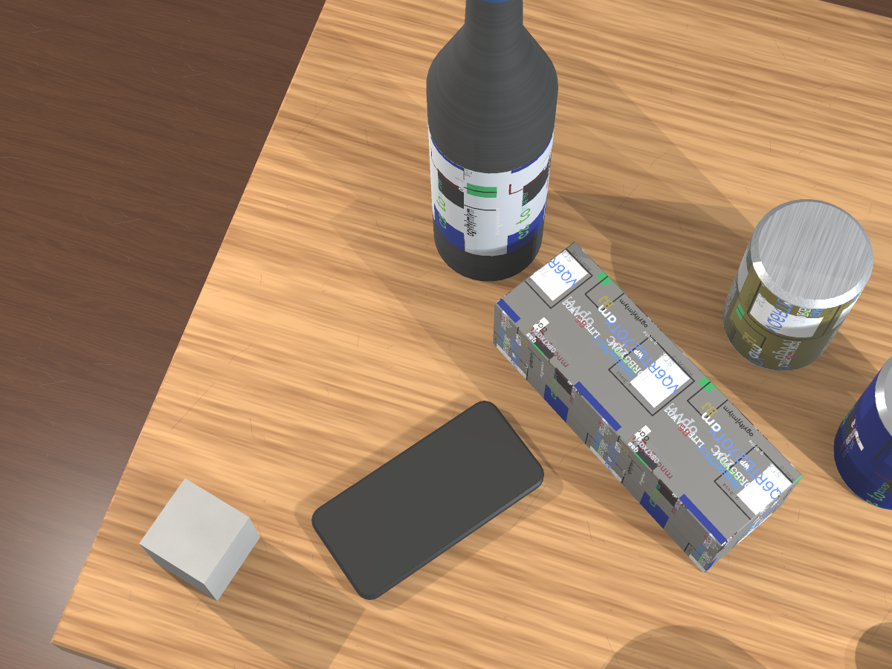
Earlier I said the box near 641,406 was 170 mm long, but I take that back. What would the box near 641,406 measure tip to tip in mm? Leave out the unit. 208
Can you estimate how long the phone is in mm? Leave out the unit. 142
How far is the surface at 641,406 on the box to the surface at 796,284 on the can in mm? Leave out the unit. 117
